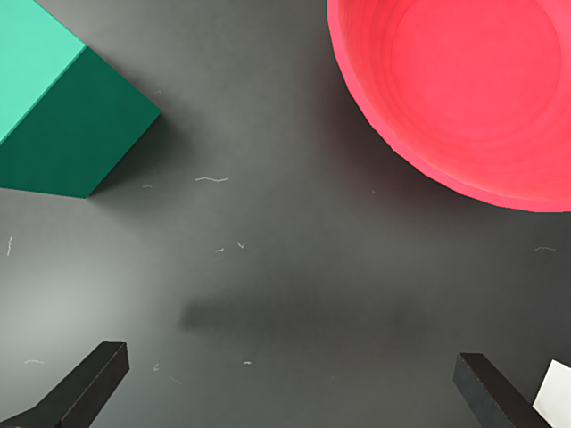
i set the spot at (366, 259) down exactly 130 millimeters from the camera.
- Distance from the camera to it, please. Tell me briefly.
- 130 millimeters from the camera.
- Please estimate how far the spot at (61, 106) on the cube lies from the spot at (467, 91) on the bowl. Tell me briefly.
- Straight line: 145 millimeters.
